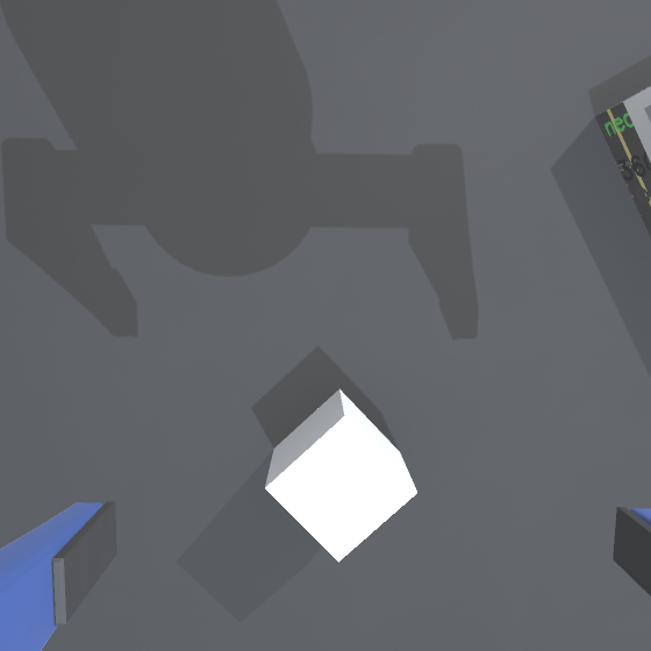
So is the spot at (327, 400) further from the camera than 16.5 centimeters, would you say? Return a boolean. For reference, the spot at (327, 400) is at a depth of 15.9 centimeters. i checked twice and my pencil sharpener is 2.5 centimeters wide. false
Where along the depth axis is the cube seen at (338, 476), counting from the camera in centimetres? 13.3
